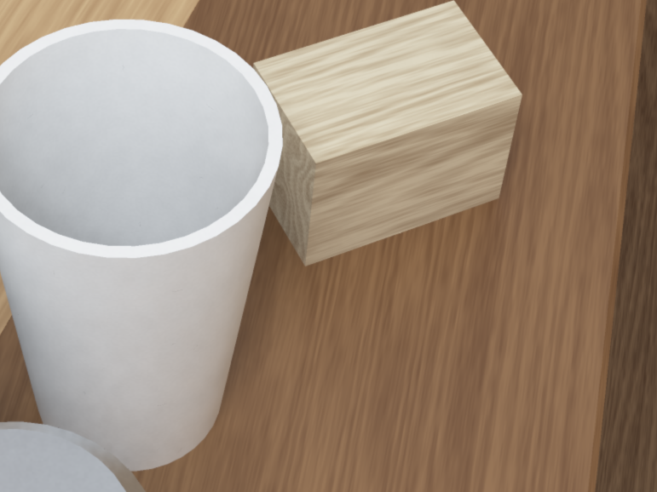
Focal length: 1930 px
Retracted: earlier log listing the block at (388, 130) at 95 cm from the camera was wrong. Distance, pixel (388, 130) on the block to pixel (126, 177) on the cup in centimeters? 7.3 cm
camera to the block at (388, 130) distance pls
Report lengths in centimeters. 50 cm
